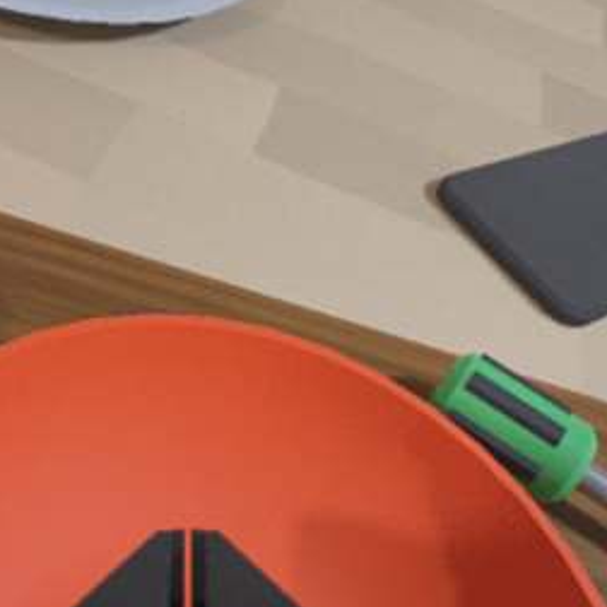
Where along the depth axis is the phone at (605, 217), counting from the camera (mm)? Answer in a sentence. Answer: The camera sees the phone at (605, 217) at a depth of 388mm.
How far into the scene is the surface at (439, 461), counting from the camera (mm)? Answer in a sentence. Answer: The surface at (439, 461) has a depth from the camera of 232mm.
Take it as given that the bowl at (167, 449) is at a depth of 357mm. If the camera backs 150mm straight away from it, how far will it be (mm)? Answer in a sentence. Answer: Going by the figure you gave, it's 507mm.
